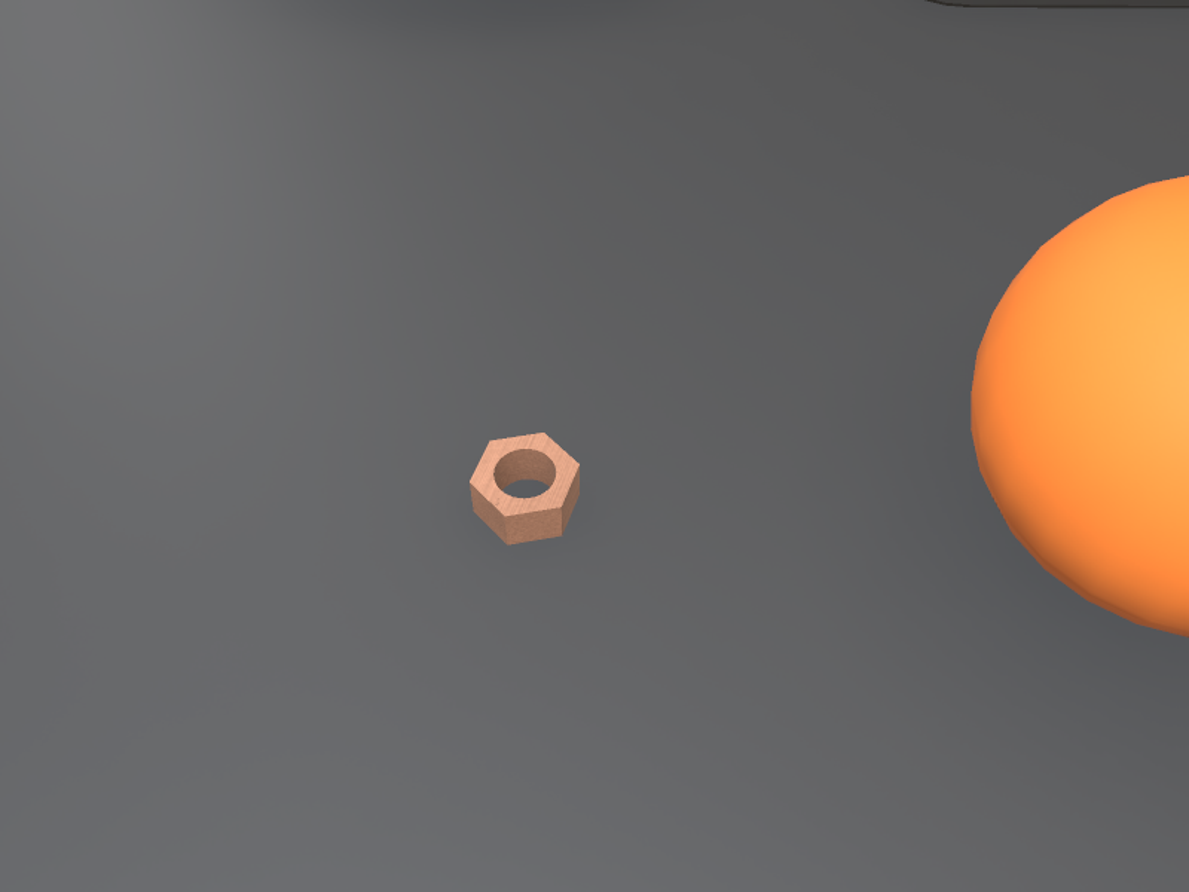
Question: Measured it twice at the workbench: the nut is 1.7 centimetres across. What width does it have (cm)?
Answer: The answer is 1.7 cm.

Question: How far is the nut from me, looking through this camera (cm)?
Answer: The camera is 18.1 cm from the nut.

